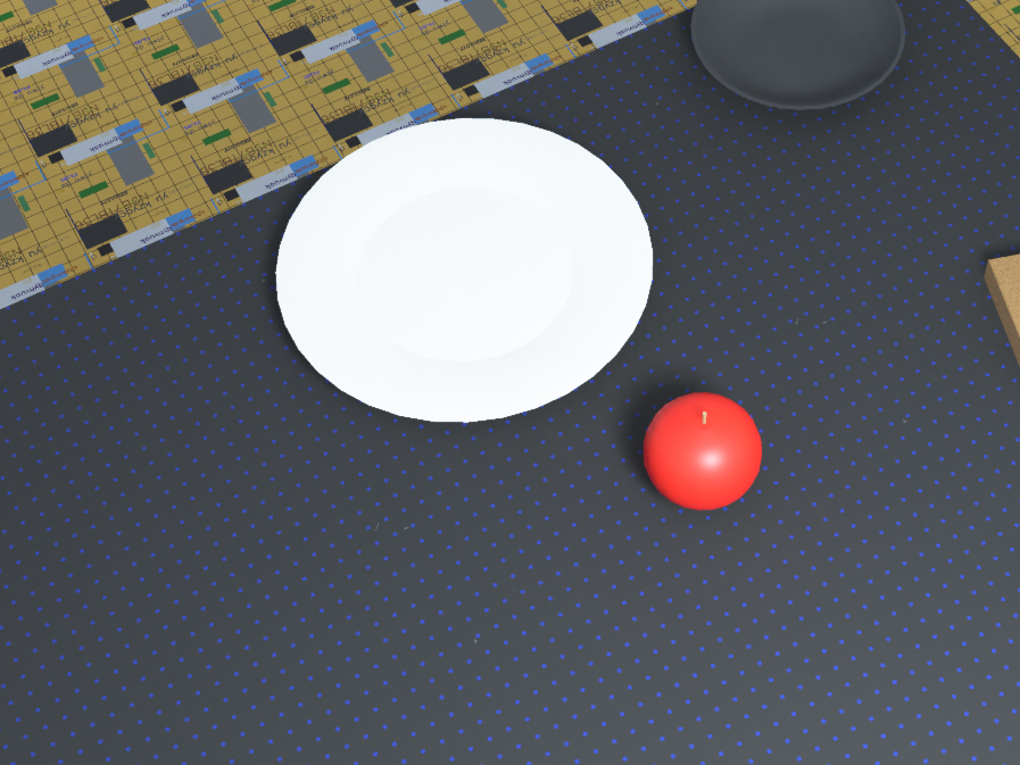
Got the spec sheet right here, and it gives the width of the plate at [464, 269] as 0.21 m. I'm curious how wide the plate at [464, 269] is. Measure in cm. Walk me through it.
Physical size ≈ 21.0 cm (given)
No estimate is needed, so the answer is 21.0 cm.
